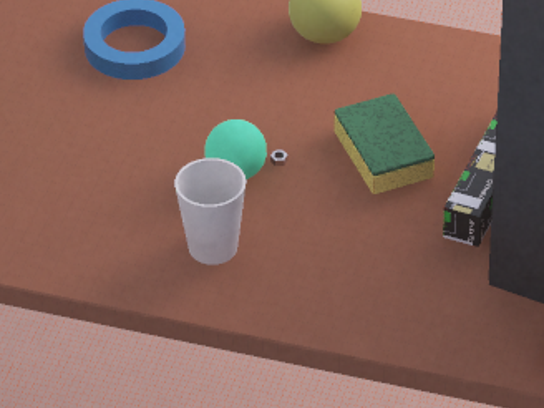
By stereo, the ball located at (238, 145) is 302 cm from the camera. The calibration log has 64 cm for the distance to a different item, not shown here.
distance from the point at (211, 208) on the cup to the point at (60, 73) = 38 cm.
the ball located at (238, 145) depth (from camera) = 302 cm.
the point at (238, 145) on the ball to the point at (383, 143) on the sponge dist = 16 cm.
